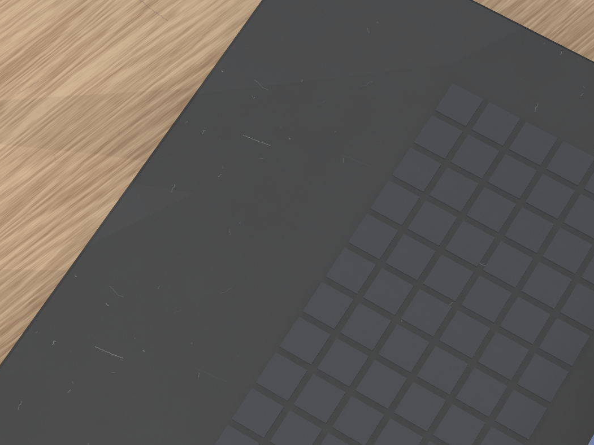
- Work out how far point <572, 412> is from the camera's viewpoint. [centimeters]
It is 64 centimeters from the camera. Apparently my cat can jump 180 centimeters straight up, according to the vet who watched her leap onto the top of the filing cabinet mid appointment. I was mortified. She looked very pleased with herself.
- You said it's 64 cm.
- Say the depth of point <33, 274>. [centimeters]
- 67.7 cm from the camera.
